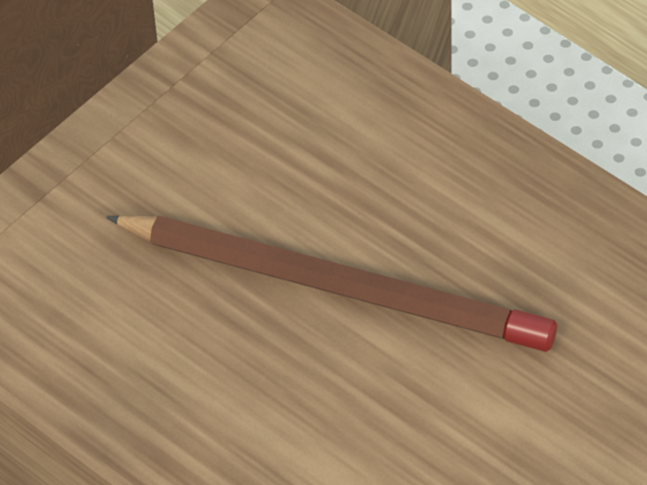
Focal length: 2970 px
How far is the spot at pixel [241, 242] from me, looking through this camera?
93.1 cm

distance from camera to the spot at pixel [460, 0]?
142 cm

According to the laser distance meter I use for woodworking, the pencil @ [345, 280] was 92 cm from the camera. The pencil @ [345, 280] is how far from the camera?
92 cm

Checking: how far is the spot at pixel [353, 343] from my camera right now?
91.7 cm

